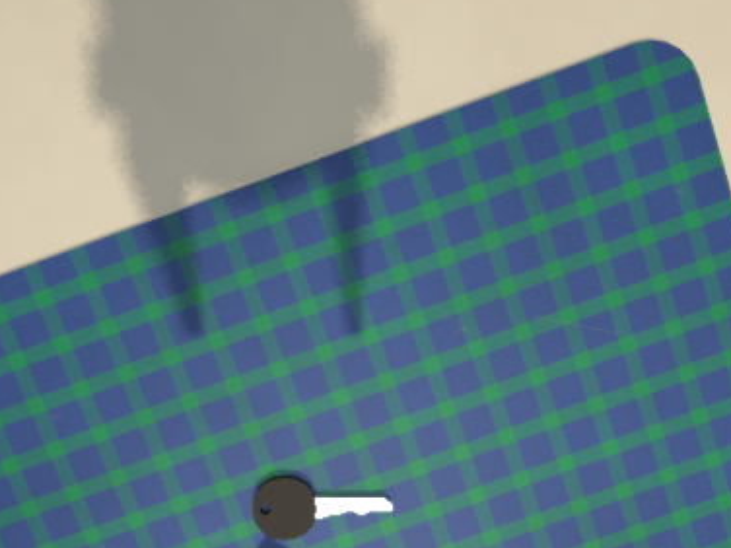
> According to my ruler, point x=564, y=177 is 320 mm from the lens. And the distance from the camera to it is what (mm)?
320
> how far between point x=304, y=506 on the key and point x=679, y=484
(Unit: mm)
184
